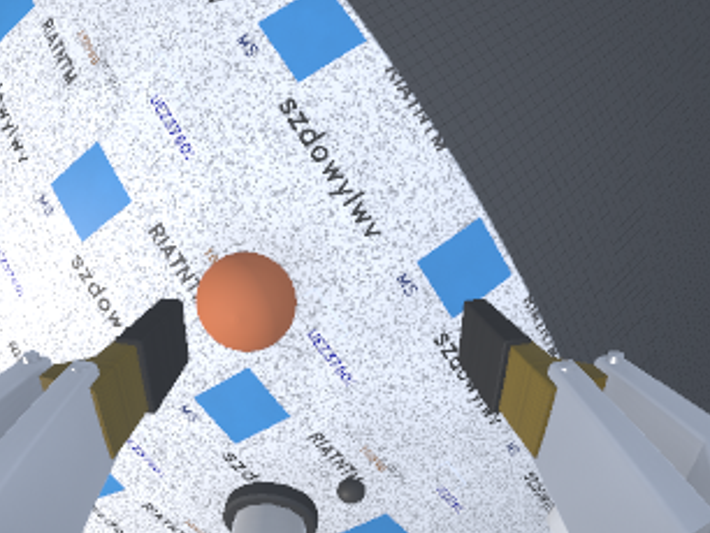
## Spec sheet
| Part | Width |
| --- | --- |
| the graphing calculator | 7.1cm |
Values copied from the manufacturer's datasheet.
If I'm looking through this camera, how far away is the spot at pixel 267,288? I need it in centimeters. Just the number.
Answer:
23.3
